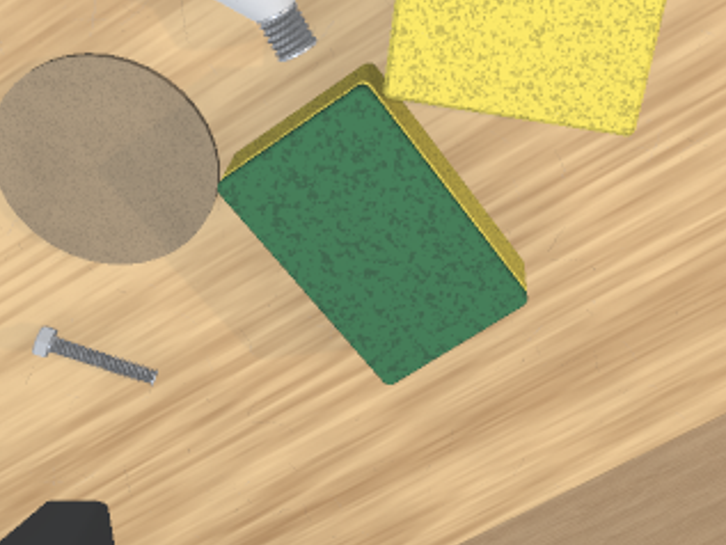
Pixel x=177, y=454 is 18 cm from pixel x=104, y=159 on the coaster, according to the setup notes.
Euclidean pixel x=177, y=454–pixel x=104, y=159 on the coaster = 18 cm
